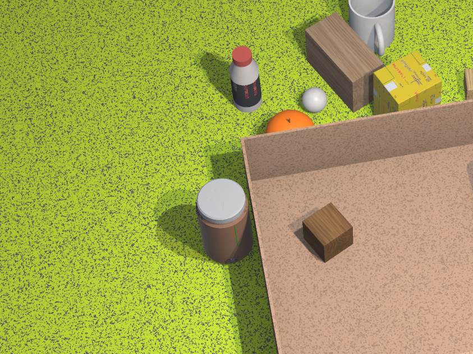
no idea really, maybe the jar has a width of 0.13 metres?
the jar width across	0.07 metres
